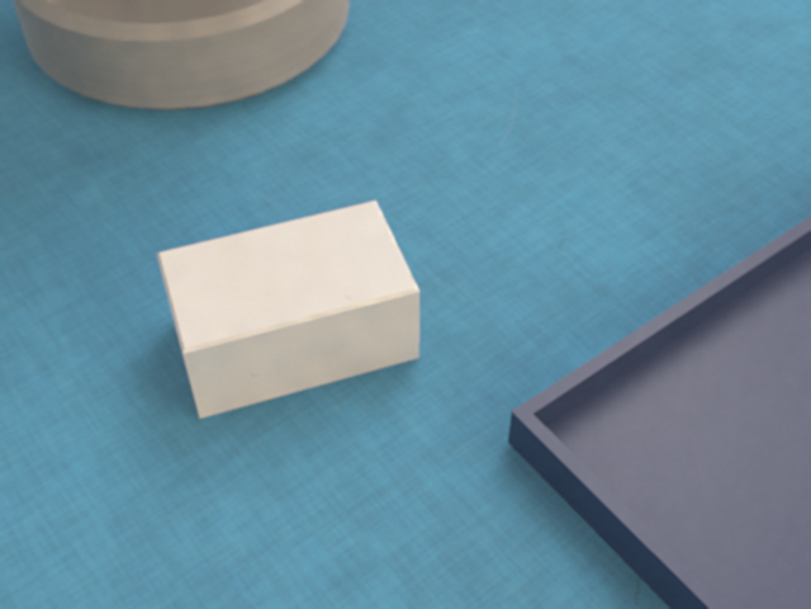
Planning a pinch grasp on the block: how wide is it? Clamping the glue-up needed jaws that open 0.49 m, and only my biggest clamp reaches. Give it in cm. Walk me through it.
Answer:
Depth ≈ 25.8 cm
Edge pixels: (178, 336), (411, 274)
Size in the image = √((411 - 178)² + (336 - 274)²) = 241 px
Focal length ≈ 1020 px
Real size = depth × size in the image / focal length = 25.8 × 241 / 1020 = 6.1 cm
